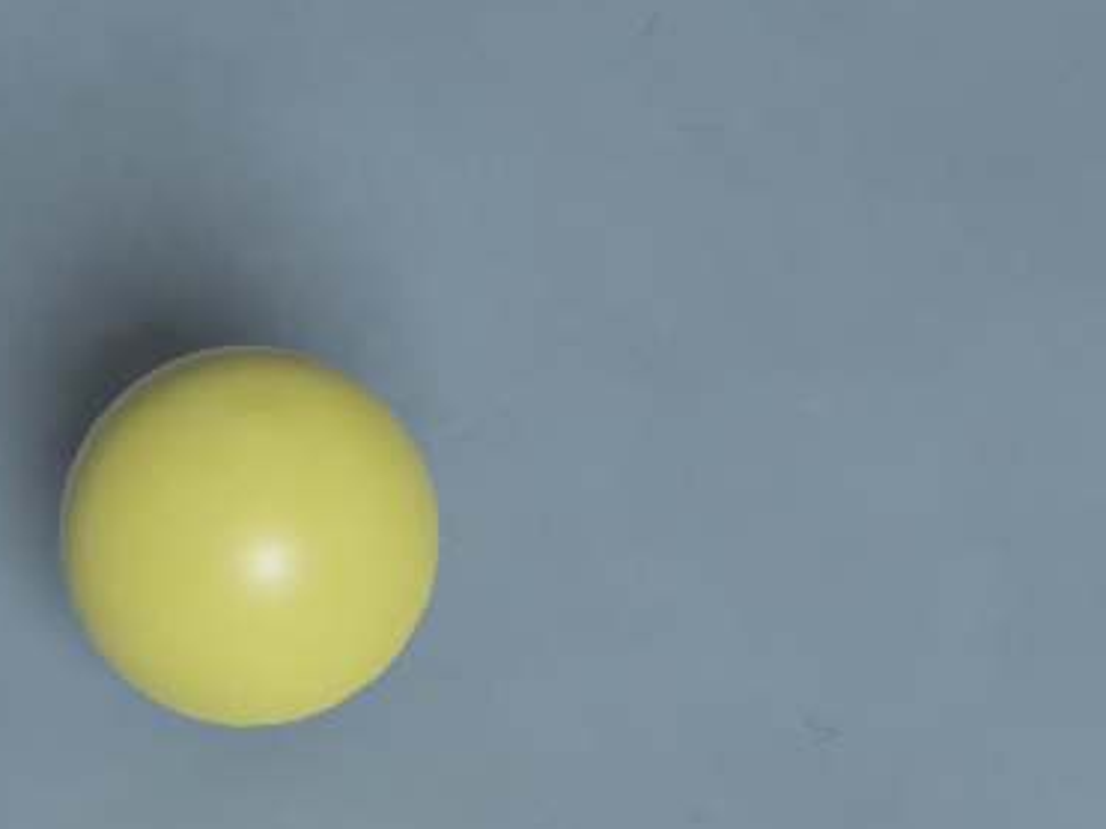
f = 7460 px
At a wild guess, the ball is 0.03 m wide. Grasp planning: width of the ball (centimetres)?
3.9cm
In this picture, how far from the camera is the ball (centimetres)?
76.2cm
